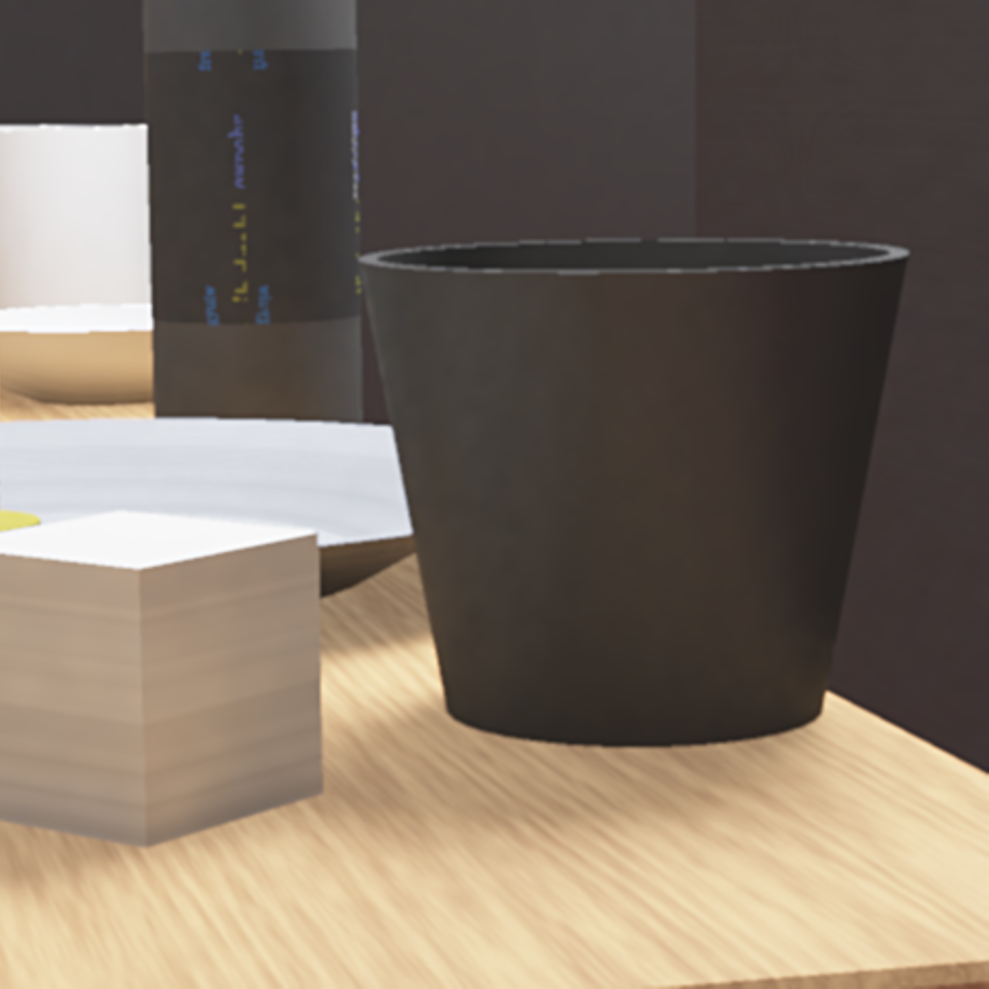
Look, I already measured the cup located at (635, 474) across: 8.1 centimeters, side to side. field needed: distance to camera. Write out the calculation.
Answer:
Physical size ≈ 8.1 cm (your figure)
Opposite edges: (404, 493), (862, 493)
Apparent size = 862 − 404 = 458 px
Focal length ≈ 3070 px
Distance from the camera = focal length × physical size / apparent size = 3070 × 8.1 / 458 = 54.3 cm
